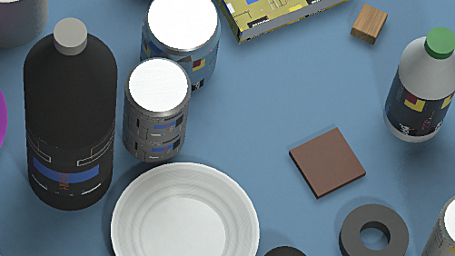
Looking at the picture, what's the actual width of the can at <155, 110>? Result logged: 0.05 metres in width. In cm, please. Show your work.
Real size = 5.0 cm, as given
No estimate is needed, so the answer is 5.0 cm.
